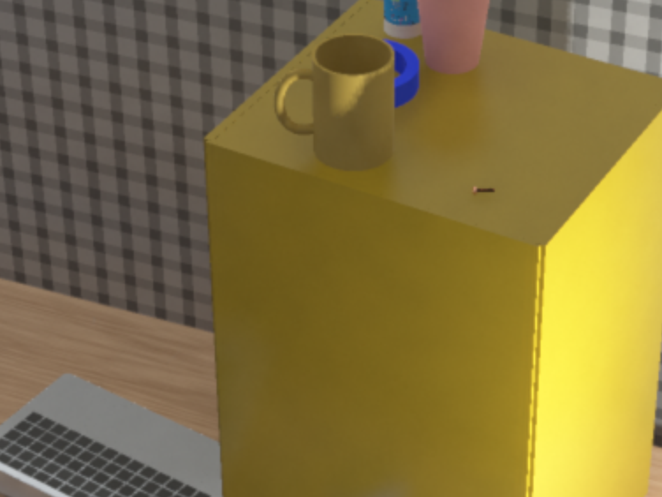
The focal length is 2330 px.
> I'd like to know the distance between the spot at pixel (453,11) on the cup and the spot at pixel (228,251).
approx. 0.32 m
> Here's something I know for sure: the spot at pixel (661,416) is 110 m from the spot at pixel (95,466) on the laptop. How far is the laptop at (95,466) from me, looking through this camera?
approx. 2.66 m
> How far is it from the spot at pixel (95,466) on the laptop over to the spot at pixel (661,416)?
I think there's been a mix-up: it looks like 0.73 m, not 110 m.
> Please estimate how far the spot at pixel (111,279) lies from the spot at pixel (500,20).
approx. 0.75 m
